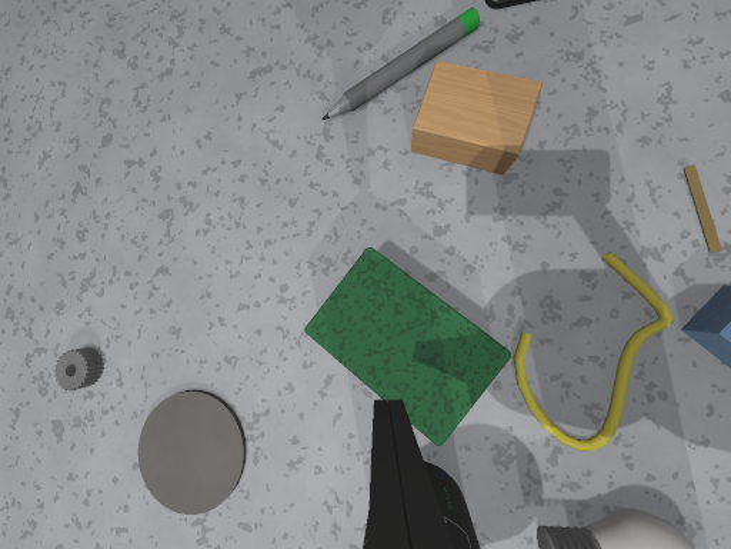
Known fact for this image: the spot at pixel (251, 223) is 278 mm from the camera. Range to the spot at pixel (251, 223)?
278 mm from the camera.

